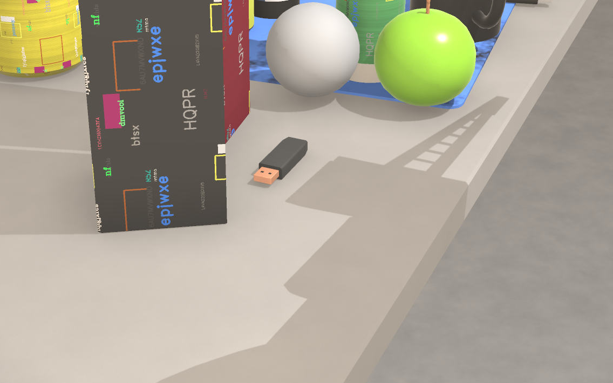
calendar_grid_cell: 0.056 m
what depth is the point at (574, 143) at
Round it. Maybe 2.45 m.
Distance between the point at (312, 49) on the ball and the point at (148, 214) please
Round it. Around 0.19 m.
